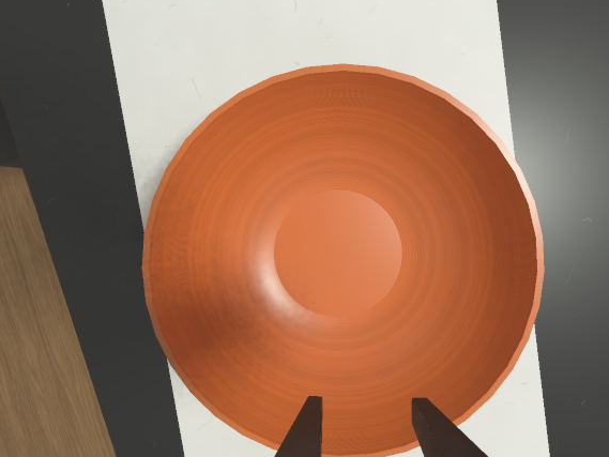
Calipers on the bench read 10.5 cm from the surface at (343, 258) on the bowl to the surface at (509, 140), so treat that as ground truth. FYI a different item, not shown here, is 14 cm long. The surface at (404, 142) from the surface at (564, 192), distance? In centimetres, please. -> 9.2 cm.
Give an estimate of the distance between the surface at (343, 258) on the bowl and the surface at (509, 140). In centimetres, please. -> 10.5 cm.
